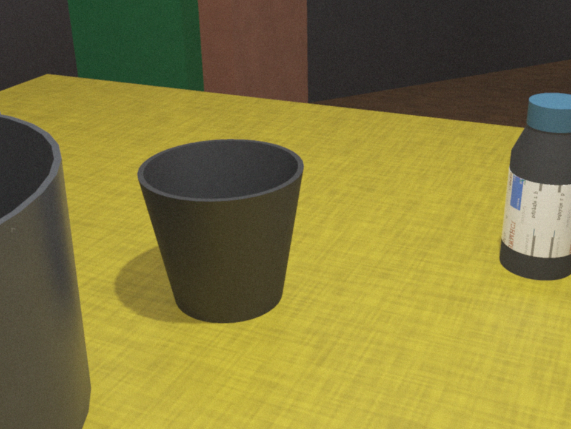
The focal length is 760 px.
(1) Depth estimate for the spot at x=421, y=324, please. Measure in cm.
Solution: It's roughly 39.9 centimeters from the lens.
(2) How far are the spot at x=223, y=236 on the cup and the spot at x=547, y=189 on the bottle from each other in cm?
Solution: roughly 17.8 centimeters
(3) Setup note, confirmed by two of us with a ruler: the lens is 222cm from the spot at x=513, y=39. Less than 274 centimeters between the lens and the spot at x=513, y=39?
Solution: yes
